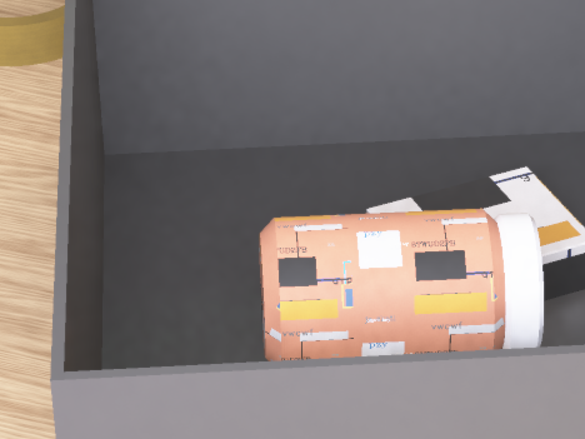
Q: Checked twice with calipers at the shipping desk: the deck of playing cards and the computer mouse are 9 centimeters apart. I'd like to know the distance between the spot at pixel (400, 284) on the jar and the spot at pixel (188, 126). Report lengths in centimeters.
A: Roughly 27.5 cm.
